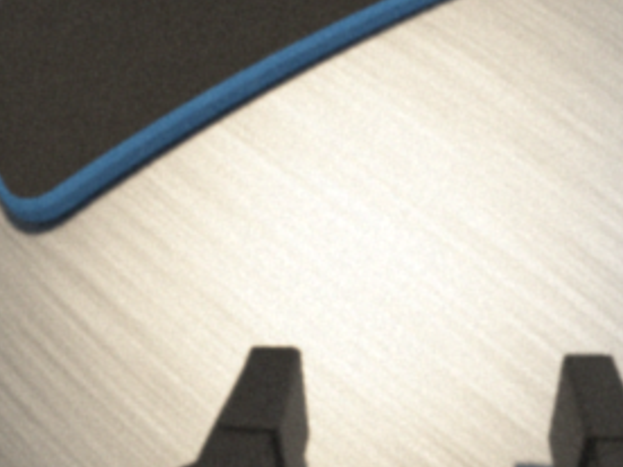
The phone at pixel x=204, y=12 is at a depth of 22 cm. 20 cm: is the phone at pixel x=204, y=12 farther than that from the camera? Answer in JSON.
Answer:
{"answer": true}
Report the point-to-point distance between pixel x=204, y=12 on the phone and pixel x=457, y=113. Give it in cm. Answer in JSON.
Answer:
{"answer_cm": 9}
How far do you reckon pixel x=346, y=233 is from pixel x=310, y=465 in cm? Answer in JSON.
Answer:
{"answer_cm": 7}
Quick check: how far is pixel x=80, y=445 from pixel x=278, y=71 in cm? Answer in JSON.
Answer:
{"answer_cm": 13}
